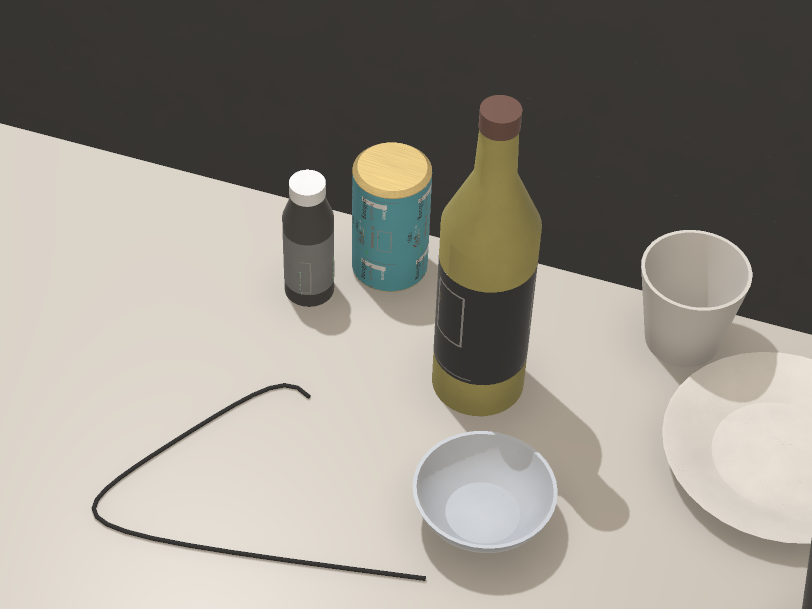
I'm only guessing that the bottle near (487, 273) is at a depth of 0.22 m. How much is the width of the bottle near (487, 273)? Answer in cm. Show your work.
Depth ≈ 137.9 cm
Edge pixels: (439, 250), (537, 260)
Size in pixels = √((537 − 439)² + (260 − 250)²) = 99 px
Focal length ≈ 1830 px
Physical size = depth × size in pixels / focal length = 137.9 × 99 / 1830 = 7.5 cm
